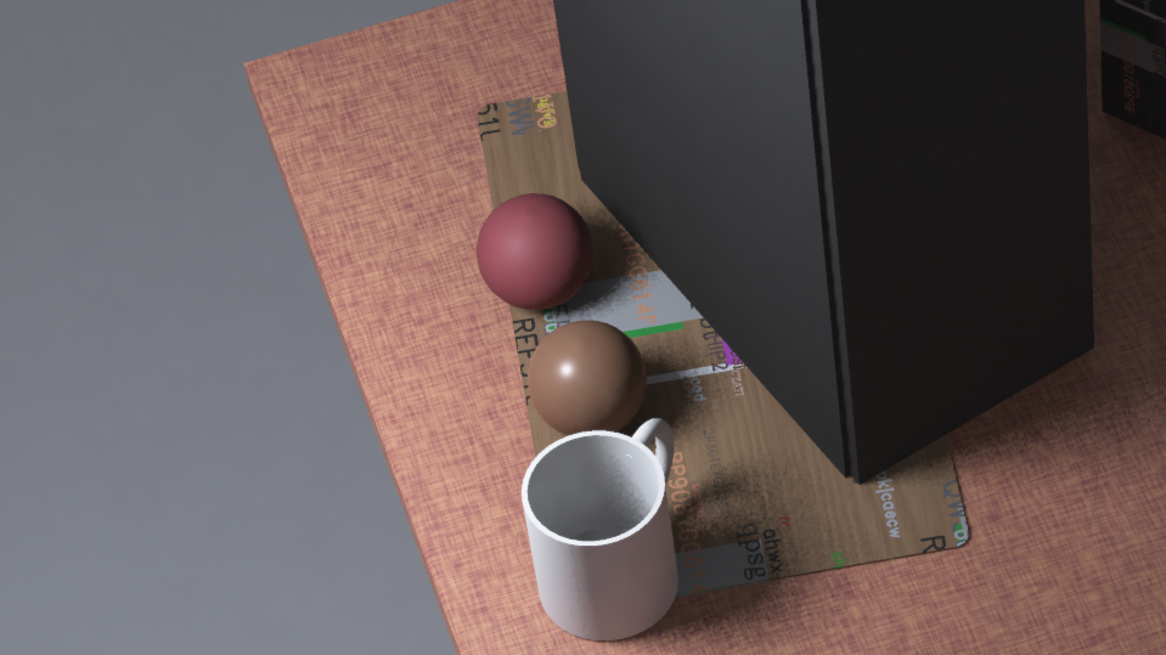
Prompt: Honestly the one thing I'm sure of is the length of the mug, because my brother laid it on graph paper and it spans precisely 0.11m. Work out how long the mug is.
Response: 0.11m

